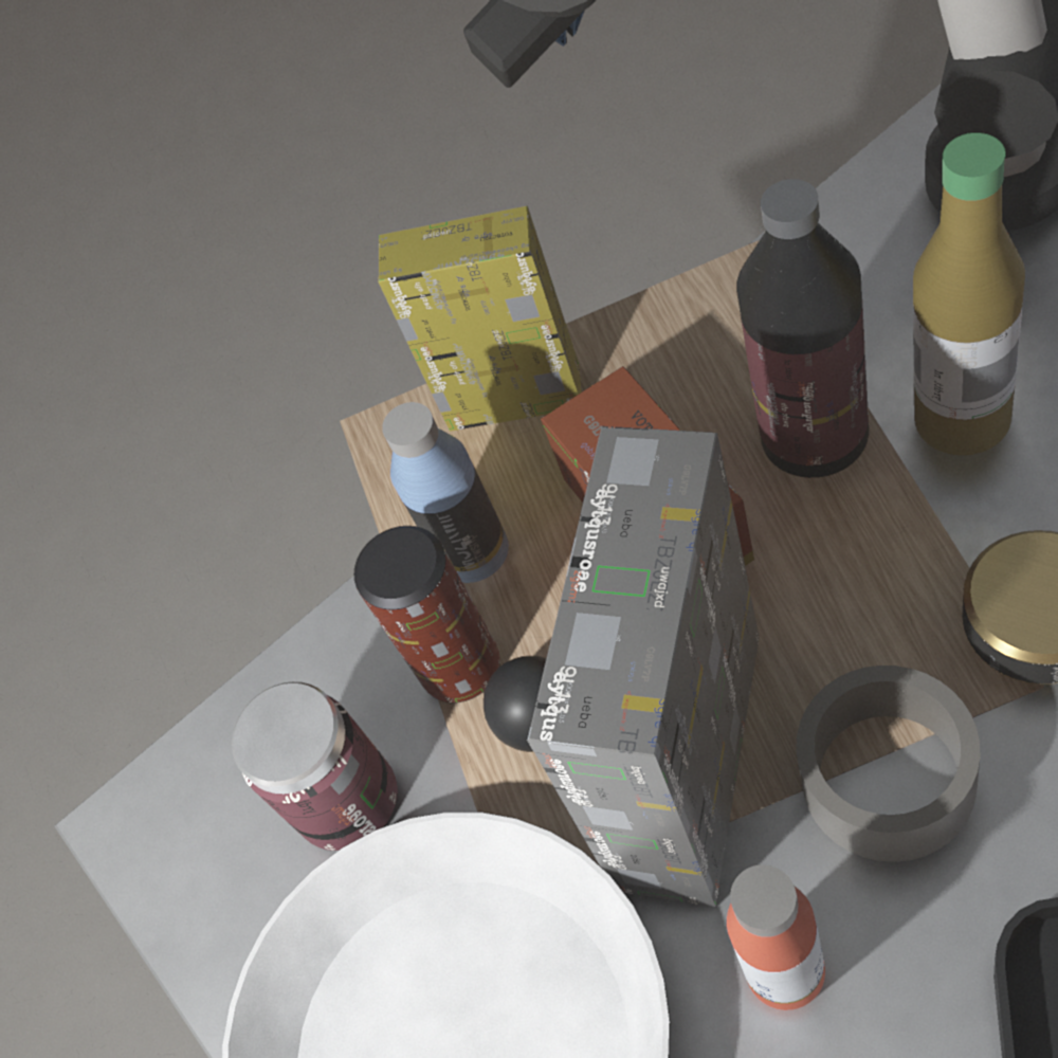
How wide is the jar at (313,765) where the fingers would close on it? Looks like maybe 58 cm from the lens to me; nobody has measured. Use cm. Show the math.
Depth ≈ 80.8 cm
Edges: (273, 808), (356, 724)
Size in pixels = √((356 − 273)² + (808 − 724)²) = 118 px
Focal length ≈ 1460 px
Actual size = depth × size in pixels ÷ focal length = 80.8 × 118 ÷ 1460 = 6.5 cm
